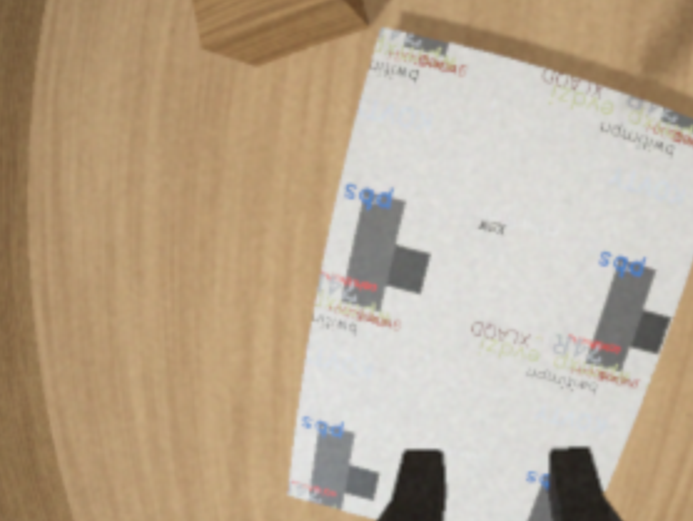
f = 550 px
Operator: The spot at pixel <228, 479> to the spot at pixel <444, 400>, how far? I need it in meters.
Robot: About 0.109 m, straight-line.
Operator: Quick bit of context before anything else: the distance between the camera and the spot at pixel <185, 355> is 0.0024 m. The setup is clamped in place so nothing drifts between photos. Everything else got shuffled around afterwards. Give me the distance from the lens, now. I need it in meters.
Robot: That 0.0024 m doesn't fit this picture. I'd estimate 0.222 m.
